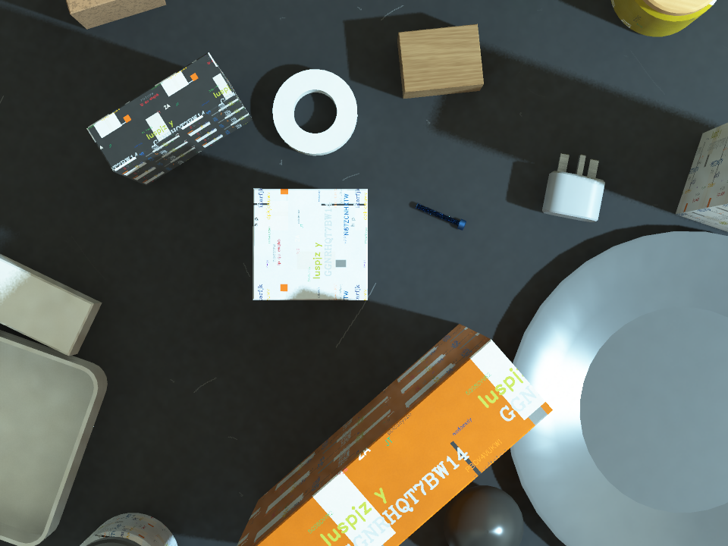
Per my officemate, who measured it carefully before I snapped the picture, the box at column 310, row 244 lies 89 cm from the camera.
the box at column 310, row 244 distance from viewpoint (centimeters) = 89
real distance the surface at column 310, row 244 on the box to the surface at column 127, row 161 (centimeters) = 11.5
